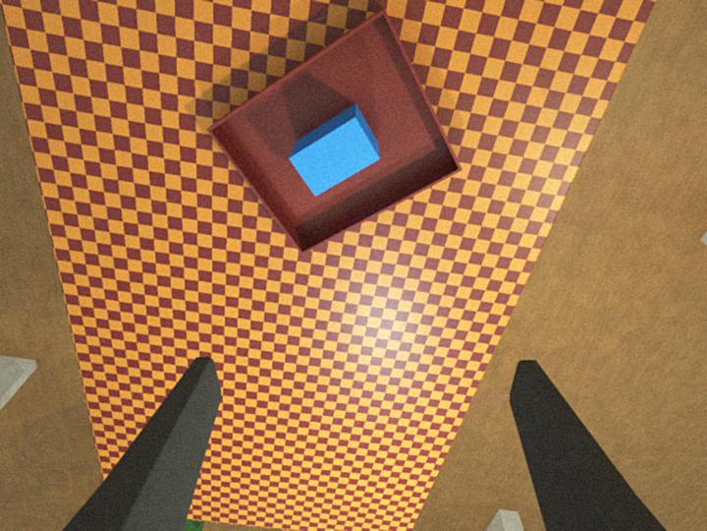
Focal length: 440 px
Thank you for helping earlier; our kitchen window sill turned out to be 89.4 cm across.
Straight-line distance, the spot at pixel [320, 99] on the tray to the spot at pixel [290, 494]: 65.1 cm.
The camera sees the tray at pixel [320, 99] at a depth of 40.9 cm.
